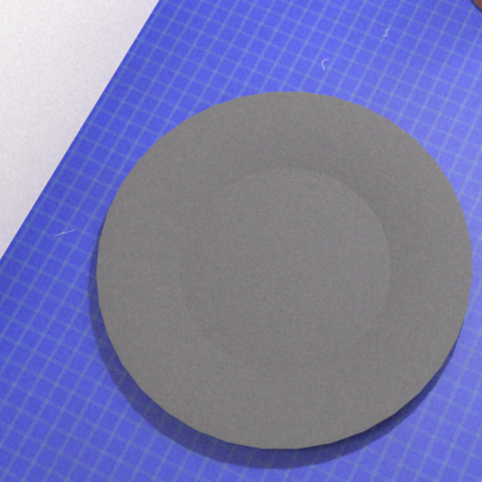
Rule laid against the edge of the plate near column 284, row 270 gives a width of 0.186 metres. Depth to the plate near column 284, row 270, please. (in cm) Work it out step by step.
Actual size = 18.6 cm (from the question)
Endpoints: (96, 270), (471, 270)
Apparent size = 471 - 96 = 375 px
Focal length ≈ 970 px
Depth = focal length × actual size / apparent size = 970 × 18.6 / 375 = 48.1 cm
